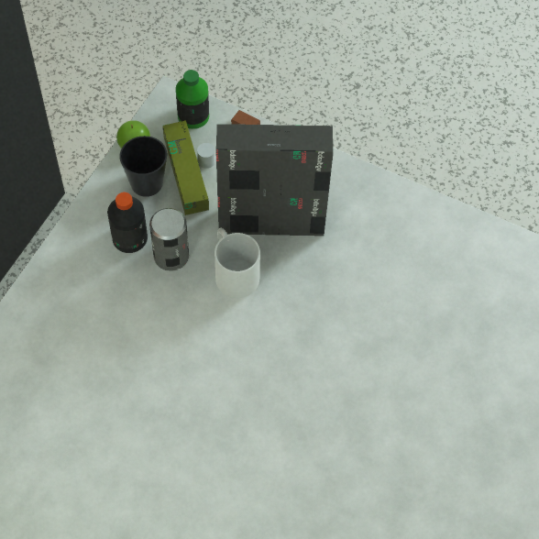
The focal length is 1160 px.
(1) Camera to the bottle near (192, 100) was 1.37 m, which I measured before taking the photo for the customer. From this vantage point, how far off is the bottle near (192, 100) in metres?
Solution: The depth is 1.37 m.
